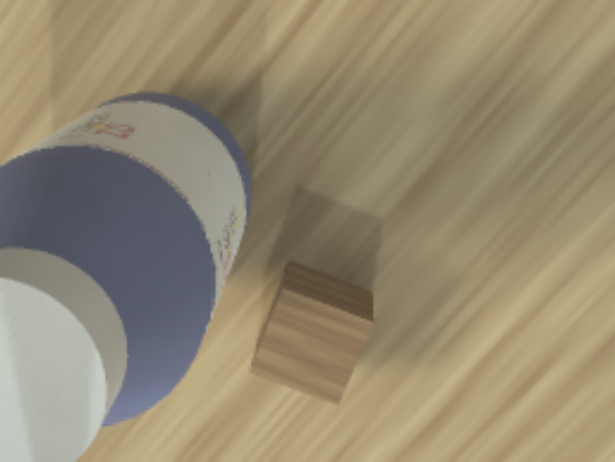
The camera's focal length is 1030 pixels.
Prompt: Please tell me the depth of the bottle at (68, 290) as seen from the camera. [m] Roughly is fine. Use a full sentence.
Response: The distance from the camera to the bottle at (68, 290) is 0.14 m.

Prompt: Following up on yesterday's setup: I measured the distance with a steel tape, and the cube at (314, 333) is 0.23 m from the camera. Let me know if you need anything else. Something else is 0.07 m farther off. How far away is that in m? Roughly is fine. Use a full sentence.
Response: That comes to 0.3 m.

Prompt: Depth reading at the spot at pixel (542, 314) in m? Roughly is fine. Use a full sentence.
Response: In camera coordinates, the spot at pixel (542, 314) has a depth of 0.25 m.

